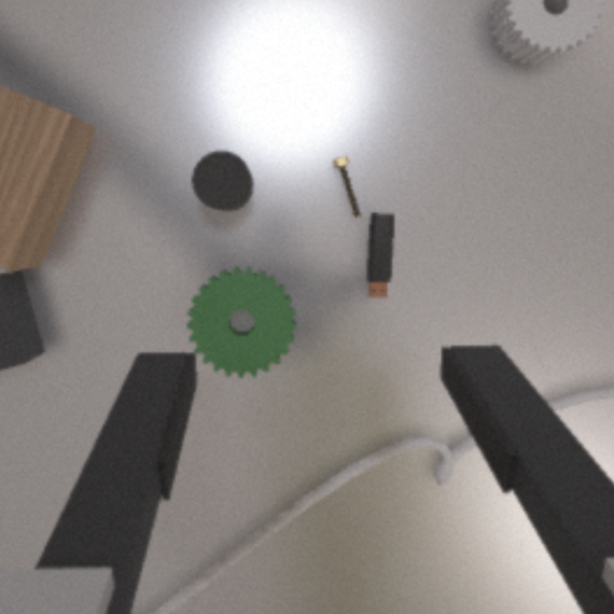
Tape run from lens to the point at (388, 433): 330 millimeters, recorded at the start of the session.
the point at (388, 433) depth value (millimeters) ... 330
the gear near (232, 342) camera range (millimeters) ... 303
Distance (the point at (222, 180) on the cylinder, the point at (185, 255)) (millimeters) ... 59
